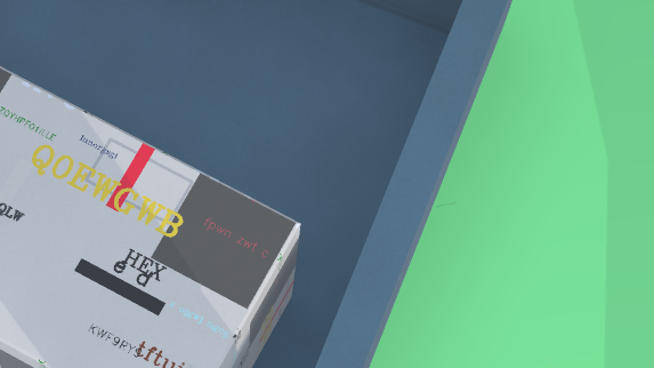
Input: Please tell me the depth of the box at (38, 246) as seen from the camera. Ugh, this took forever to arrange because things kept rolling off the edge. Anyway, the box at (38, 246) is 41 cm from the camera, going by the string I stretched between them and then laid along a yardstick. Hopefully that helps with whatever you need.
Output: 41 cm
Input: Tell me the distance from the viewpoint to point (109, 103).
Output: 48.1 cm
